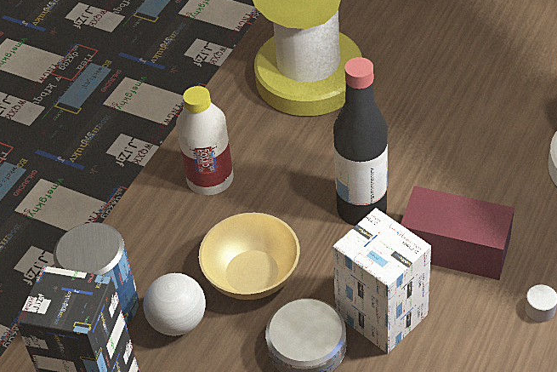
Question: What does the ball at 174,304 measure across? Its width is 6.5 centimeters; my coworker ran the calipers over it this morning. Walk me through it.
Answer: True span ≈ 6.5 cm (given)
No estimate is needed, so the answer is 6.5 cm.
